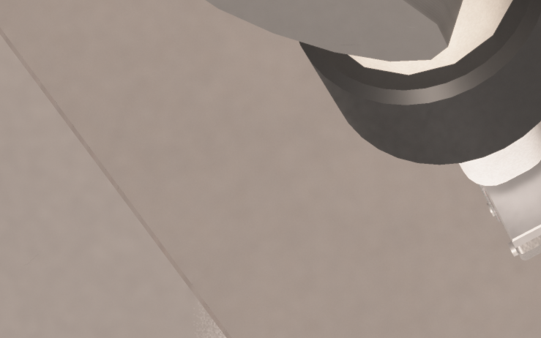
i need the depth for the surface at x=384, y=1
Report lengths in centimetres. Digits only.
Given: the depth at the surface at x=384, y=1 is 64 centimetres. 64
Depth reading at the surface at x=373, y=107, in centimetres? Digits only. 71.6
